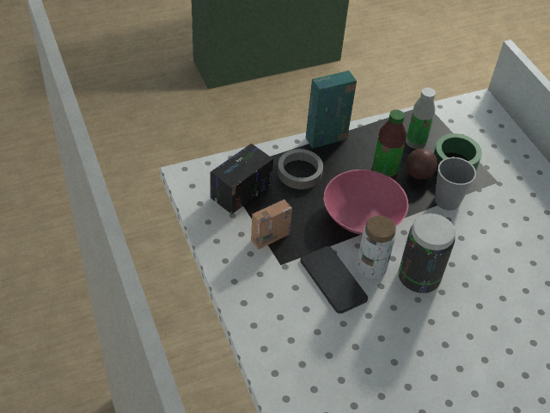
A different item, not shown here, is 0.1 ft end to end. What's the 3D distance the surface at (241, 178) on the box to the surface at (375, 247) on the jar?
1 ft.
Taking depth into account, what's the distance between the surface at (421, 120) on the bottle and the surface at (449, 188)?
0.6 ft.
